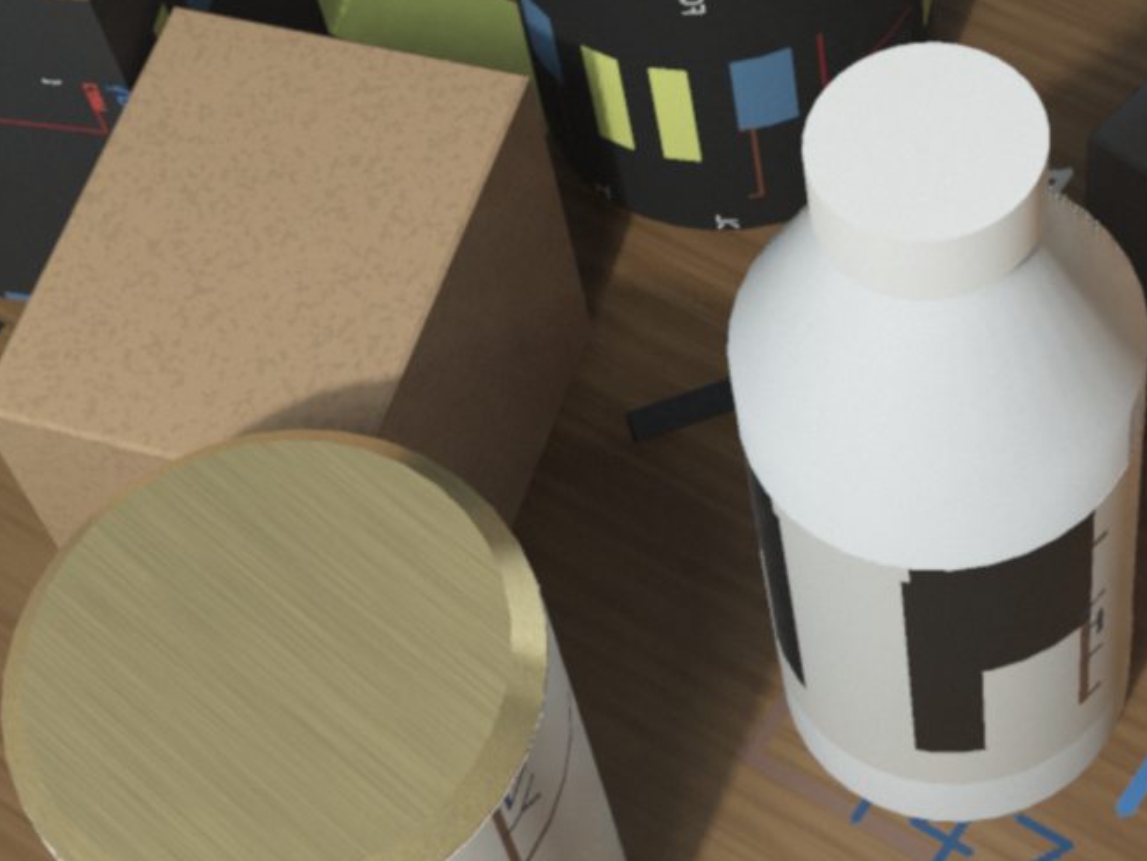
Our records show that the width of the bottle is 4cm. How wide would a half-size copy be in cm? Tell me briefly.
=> That would be 2 cm.
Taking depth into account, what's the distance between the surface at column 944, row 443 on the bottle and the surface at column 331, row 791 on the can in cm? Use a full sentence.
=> Going straight from the surface at column 944, row 443 on the bottle to the surface at column 331, row 791 on the can covers 6.8 cm.
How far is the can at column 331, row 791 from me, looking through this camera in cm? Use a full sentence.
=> The camera depth at the can at column 331, row 791 is 27.6 cm.
